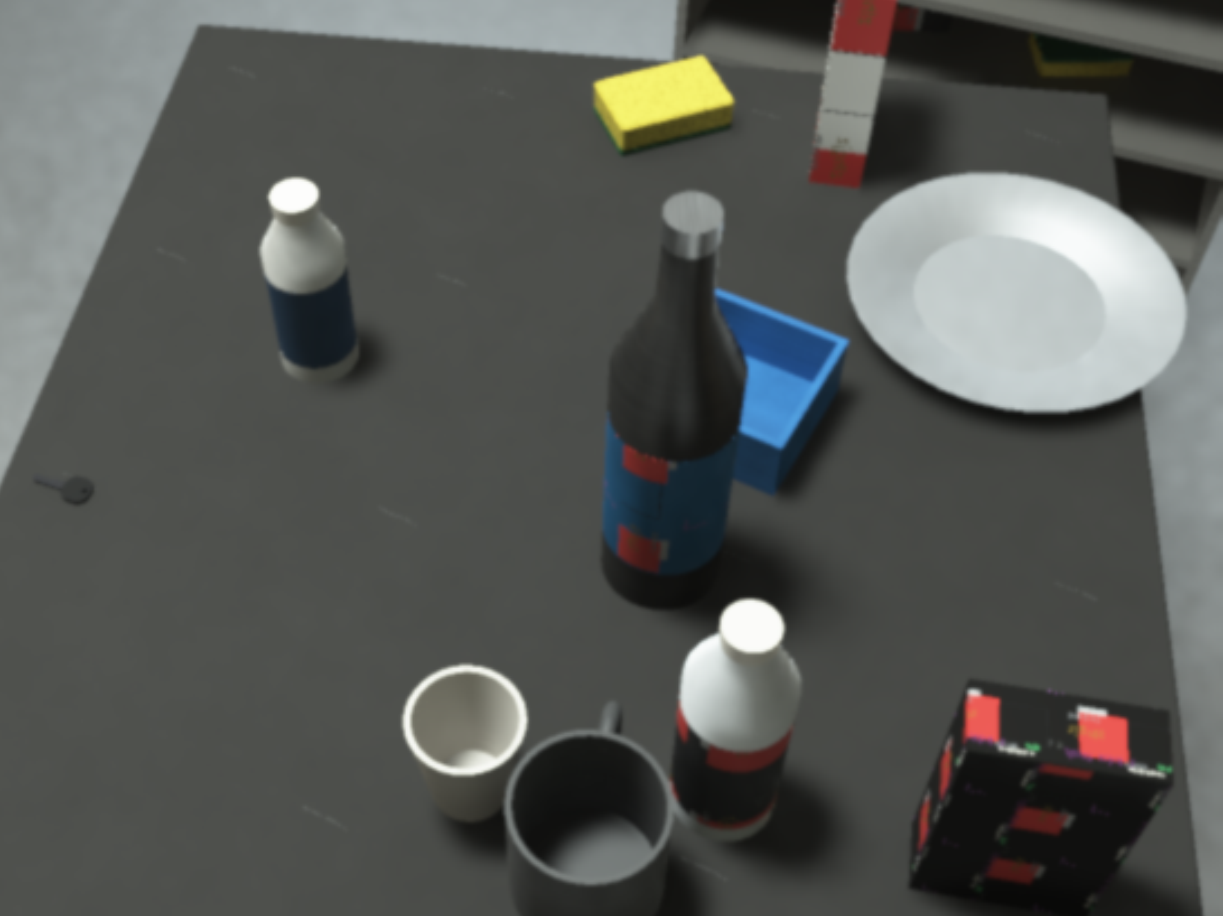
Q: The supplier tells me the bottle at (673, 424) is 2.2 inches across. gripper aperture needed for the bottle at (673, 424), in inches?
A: 2.2
